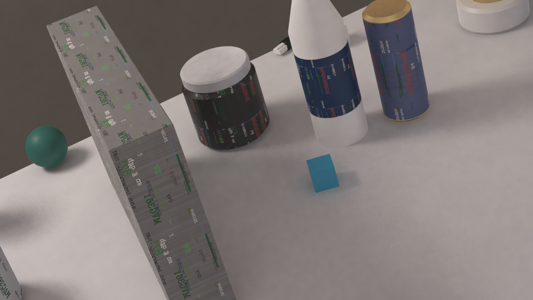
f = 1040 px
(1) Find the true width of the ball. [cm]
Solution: 5 centimetres
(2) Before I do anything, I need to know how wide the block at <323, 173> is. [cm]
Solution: 2.6 centimetres
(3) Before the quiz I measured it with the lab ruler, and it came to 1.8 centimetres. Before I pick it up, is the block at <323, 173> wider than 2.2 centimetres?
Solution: Nope
